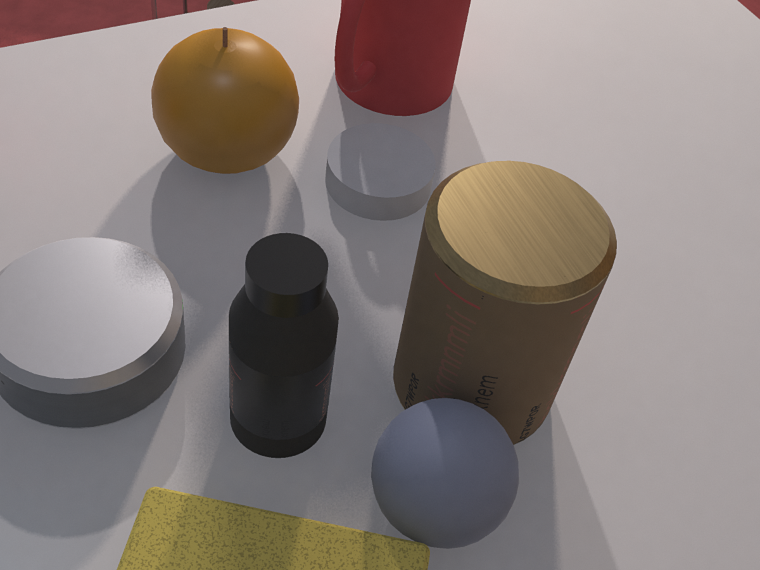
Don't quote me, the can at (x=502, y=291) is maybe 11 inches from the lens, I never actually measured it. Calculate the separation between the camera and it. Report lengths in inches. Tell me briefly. Somewhere near 13.7 inches.
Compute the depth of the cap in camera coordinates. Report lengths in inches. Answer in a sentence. The depth is 20.2 inches.
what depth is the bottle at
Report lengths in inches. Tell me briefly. Somewhere near 14.2 inches.
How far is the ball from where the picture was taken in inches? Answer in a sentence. It's roughly 14.1 inches from the lens.
